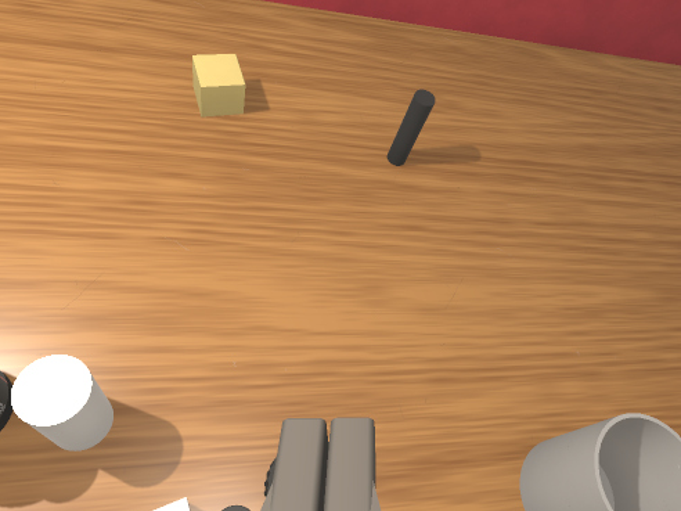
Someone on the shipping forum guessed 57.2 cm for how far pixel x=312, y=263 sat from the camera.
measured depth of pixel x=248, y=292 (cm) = 45
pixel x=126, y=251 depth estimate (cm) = 44.5
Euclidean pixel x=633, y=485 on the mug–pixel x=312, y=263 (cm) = 31.6
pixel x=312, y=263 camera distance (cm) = 47.5
